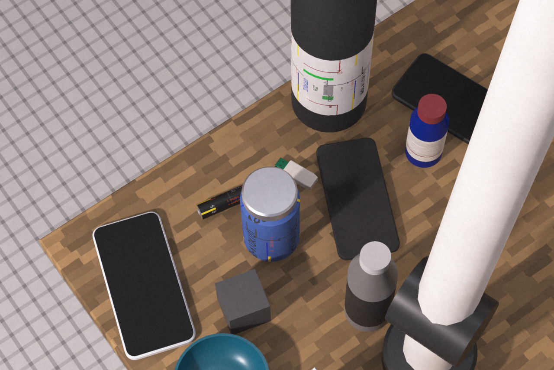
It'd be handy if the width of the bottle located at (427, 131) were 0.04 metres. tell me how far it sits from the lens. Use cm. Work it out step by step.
Actual size ≈ 4.1 cm
Edge pixels: (408, 127), (446, 134)
Size in pixels = √((446 − 408)² + (134 − 127)²) = 39 px
Focal length ≈ 1240 px
Distance from the camera = focal length × actual size ÷ size in pixels = 1240 × 4.1 ÷ 39 = 130.4 cm
